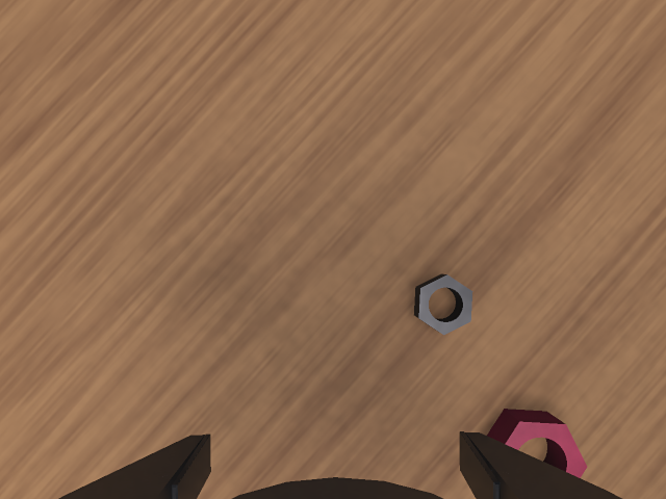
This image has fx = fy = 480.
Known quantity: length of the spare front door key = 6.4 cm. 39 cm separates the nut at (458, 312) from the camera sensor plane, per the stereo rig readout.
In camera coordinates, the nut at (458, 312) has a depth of 39 cm.
